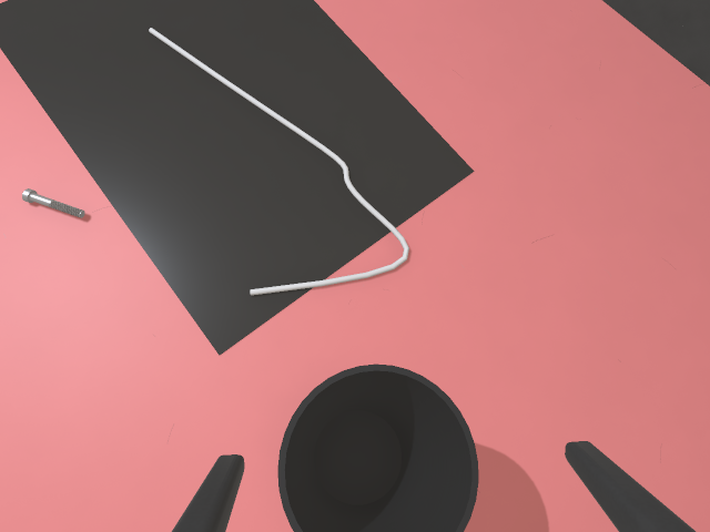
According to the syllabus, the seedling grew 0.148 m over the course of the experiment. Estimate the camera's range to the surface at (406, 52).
0.419 m

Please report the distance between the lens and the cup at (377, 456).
0.308 m

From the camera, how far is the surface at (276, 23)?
0.417 m

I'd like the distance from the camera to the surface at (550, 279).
0.362 m

